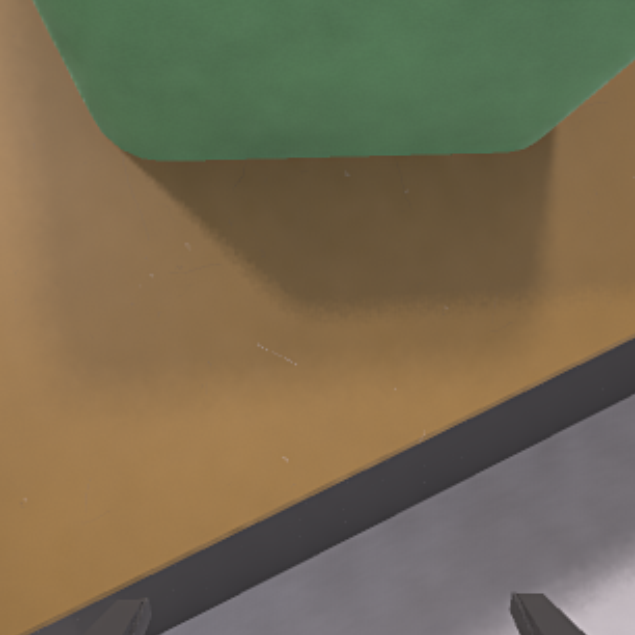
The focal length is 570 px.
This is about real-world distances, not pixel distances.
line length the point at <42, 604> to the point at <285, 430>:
0.09 m.
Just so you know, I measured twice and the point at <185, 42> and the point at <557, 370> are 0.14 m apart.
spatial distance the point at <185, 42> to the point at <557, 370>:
0.14 m.
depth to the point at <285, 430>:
0.17 m.
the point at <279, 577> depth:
0.93 m.
